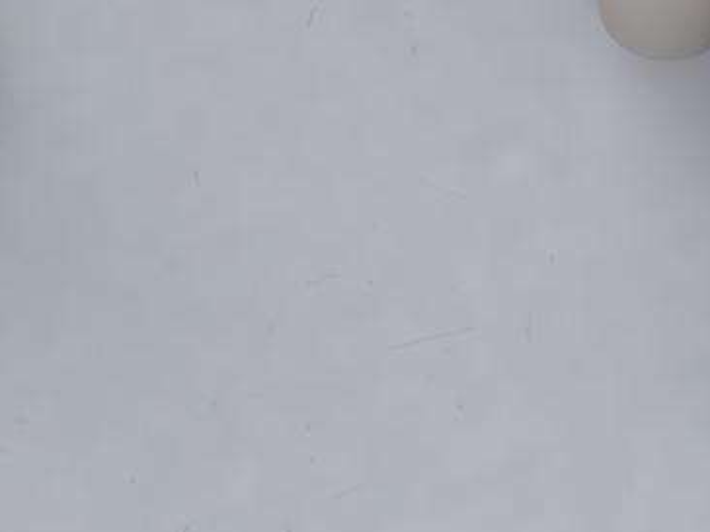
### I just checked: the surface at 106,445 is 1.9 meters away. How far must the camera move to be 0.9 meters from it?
1 meter.

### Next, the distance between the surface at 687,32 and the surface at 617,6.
About 0.03 meters.

